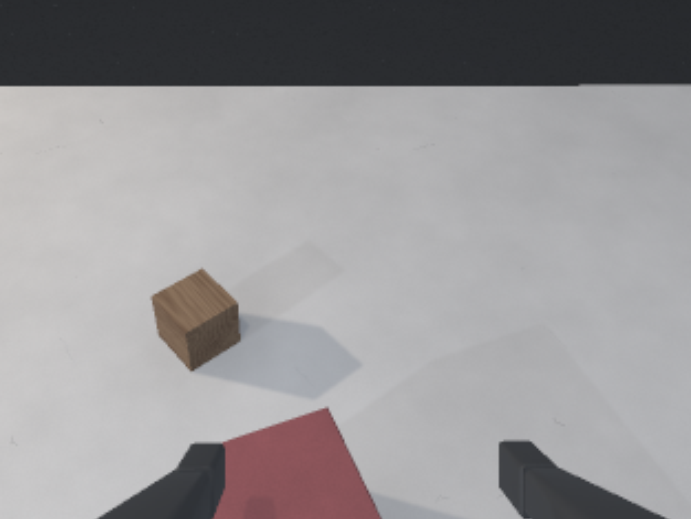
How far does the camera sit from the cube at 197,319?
Roughly 12 inches
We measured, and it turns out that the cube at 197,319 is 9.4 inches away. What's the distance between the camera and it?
9.4 inches
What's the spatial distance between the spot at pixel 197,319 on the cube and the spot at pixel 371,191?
Roughly 4.5 inches
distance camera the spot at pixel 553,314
Roughly 10.9 inches
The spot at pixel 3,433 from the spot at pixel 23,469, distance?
Roughly 0.6 inches
